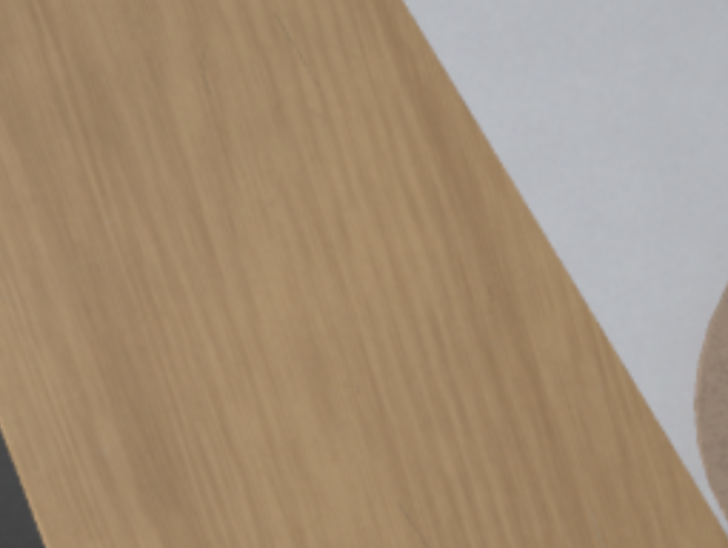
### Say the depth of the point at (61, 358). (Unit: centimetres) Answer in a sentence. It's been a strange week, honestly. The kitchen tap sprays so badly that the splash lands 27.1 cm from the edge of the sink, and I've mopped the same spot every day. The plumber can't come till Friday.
Seen from the camera, the point at (61, 358) lies at a depth of 18.9 centimetres.

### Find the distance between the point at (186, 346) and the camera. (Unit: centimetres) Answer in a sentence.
Measured from the camera, the point at (186, 346) is 18.6 centimetres away.

